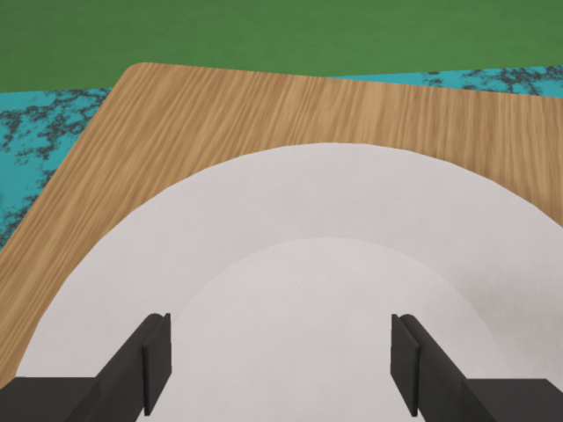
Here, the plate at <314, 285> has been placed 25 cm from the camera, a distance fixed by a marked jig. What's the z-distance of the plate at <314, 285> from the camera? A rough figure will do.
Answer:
25 cm
